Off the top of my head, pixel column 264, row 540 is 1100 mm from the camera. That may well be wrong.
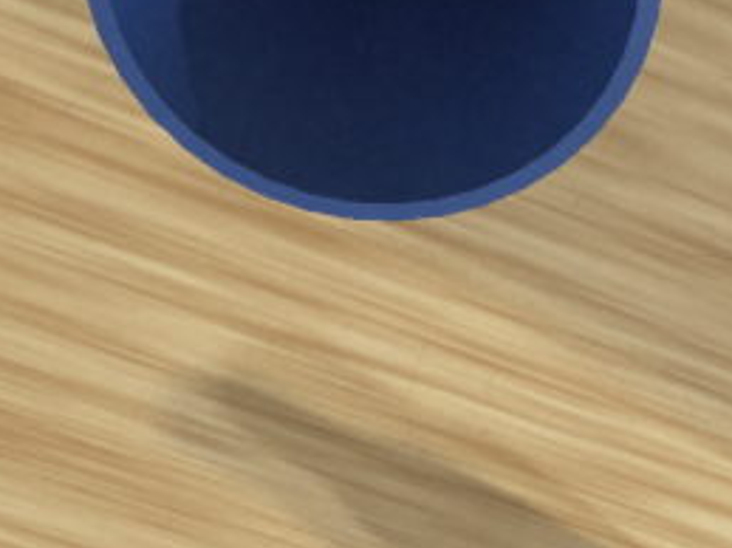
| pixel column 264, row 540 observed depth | 342 mm |
